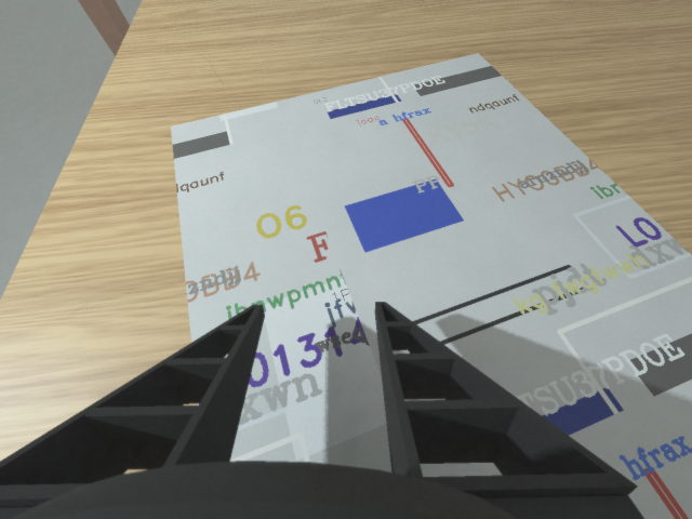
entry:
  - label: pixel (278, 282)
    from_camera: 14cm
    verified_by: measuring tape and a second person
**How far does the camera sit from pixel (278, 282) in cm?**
Pixel (278, 282) has a depth from the camera of 14cm.

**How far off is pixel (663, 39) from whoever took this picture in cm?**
Pixel (663, 39) has a depth from the camera of 22.9cm.

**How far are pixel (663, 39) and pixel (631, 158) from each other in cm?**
The distance from pixel (663, 39) to pixel (631, 158) is 15.1cm.

